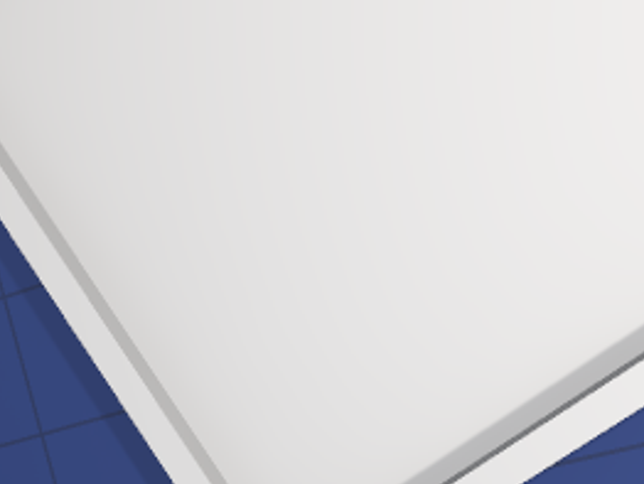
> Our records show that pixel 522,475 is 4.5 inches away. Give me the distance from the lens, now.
4.5 inches
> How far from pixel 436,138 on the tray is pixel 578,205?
1 inch
